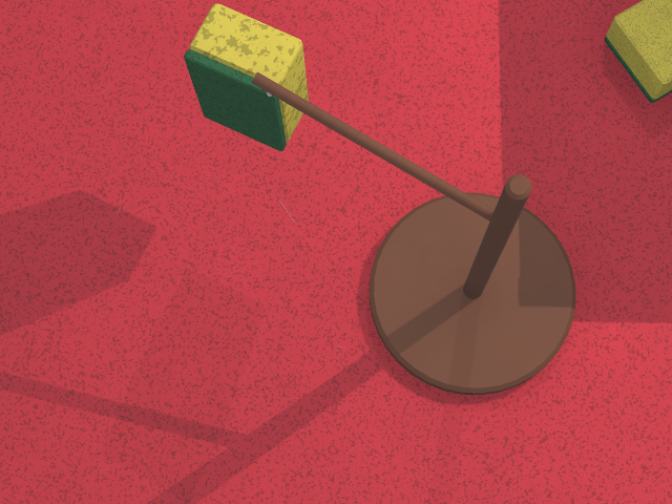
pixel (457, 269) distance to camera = 77.2 cm
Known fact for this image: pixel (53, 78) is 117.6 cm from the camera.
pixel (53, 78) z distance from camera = 117.6 cm
